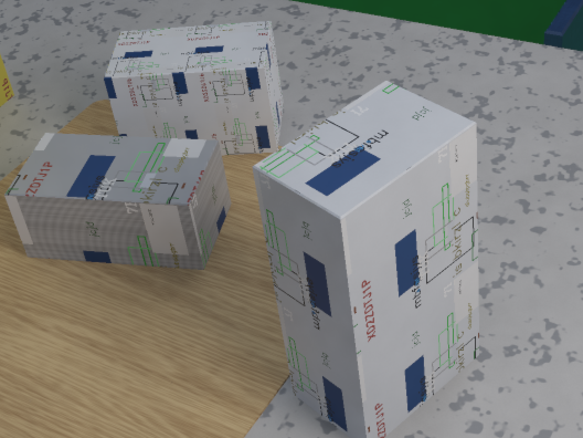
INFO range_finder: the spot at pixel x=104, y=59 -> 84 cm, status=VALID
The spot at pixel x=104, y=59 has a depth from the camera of 84 cm.
